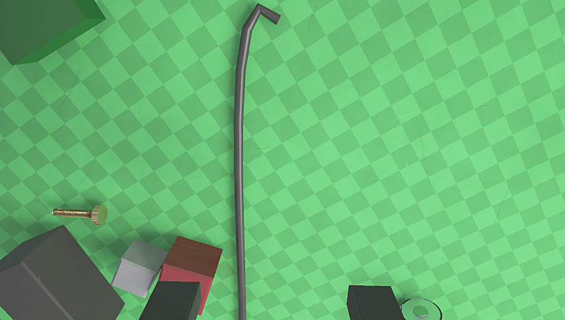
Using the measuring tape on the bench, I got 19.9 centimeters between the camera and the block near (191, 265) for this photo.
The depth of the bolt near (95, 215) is 20.3 centimeters.
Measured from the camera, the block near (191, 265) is 19.9 centimeters away.
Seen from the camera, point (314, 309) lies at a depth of 23.9 centimeters.
